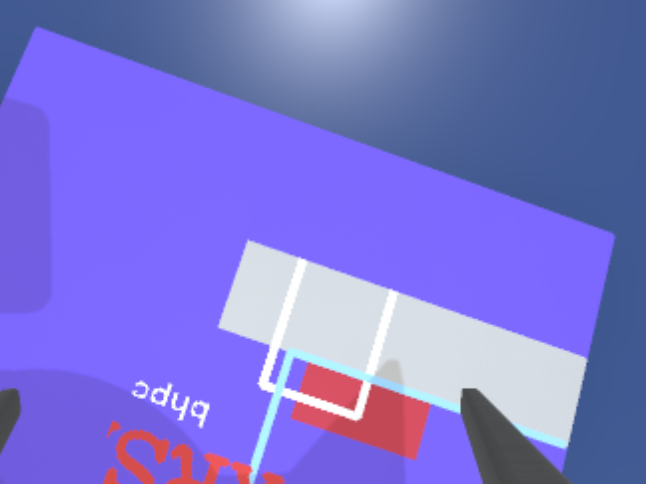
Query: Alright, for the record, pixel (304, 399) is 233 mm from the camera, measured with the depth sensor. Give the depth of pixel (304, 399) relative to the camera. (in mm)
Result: 233 mm.
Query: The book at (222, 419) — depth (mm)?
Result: 228 mm.
